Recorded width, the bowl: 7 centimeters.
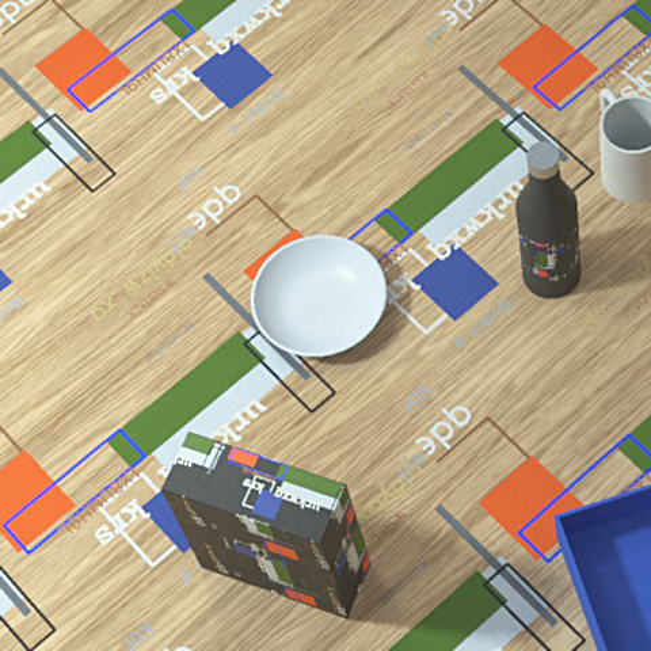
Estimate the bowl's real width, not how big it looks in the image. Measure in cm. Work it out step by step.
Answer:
Actual span ~ 7.0 cm, as given
Answer: 7.0 cm
